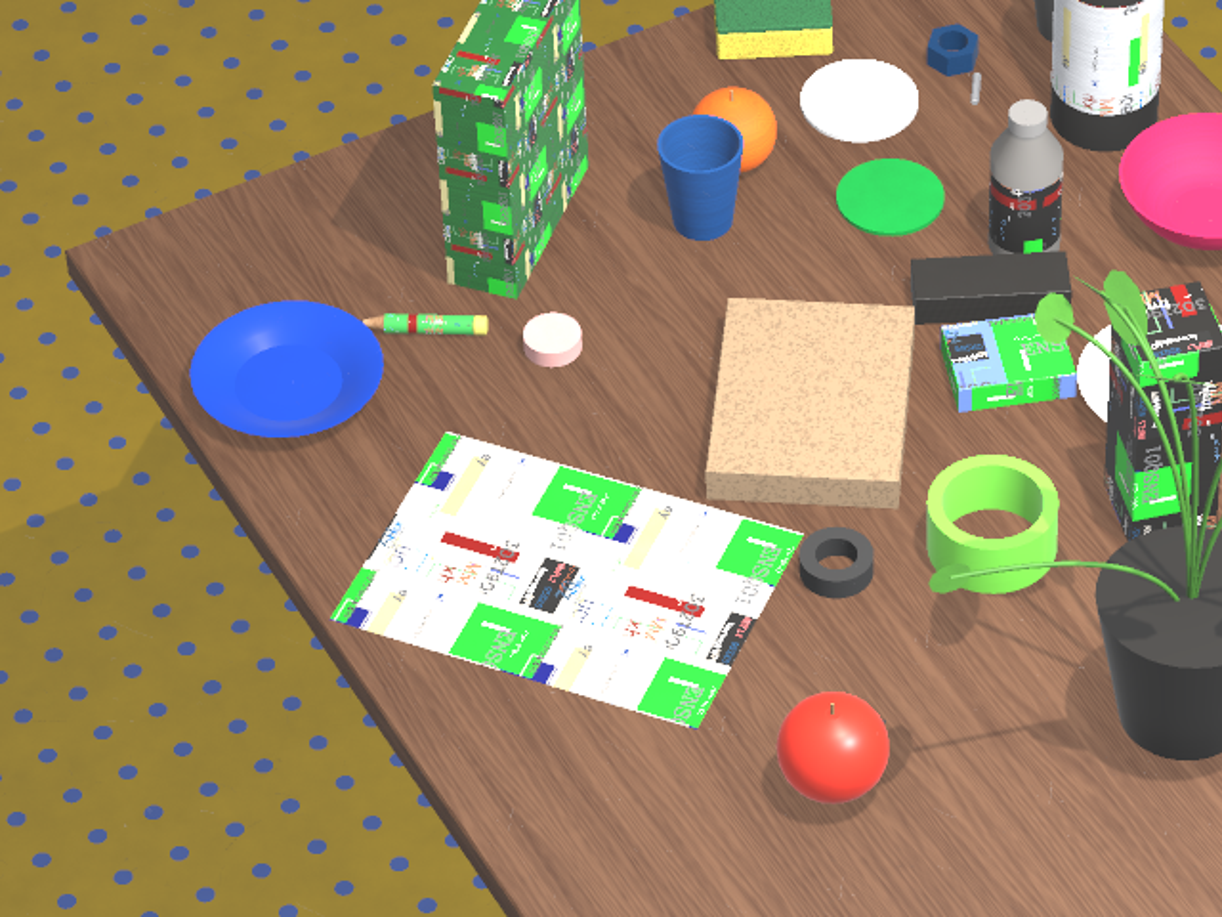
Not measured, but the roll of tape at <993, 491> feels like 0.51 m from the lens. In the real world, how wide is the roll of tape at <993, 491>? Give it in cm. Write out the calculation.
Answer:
Depth ≈ 394.8 cm
Endpoints: (928, 512), (1056, 512)
Apparent size = 1056 - 928 = 128 px
Focal length ≈ 5290 px
Real size = depth · apparent size / focal length = 394.8 · 128 / 5290 = 9.6 cm
